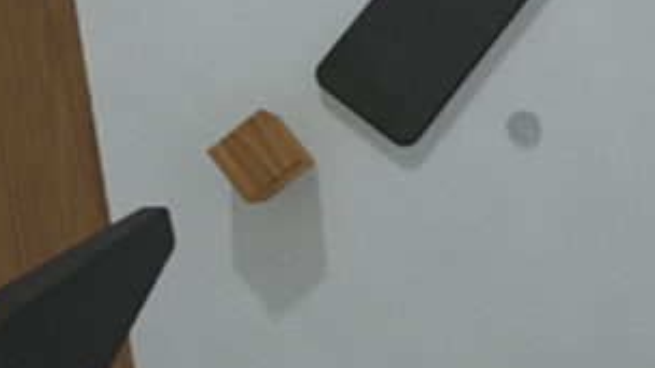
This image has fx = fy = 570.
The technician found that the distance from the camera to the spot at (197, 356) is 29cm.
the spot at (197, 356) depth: 29cm
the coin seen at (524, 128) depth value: 25.5cm
